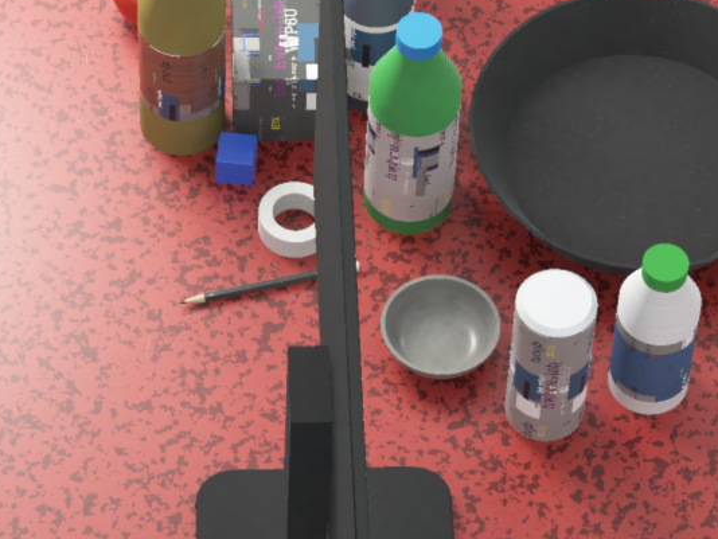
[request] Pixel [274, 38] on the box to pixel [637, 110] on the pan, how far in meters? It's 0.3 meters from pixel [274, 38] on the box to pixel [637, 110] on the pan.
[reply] 0.3
